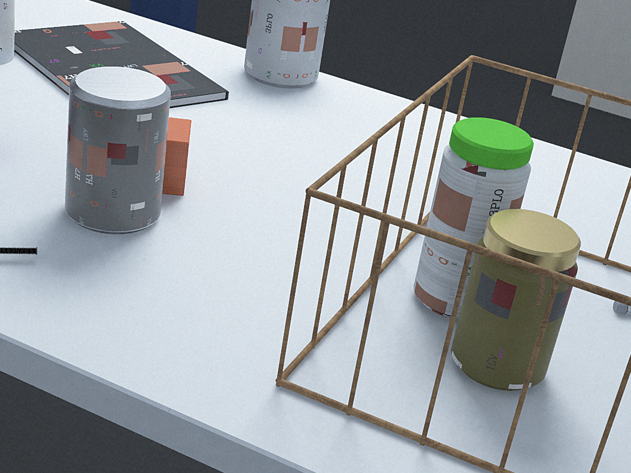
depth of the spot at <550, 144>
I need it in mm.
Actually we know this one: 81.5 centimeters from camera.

815 mm

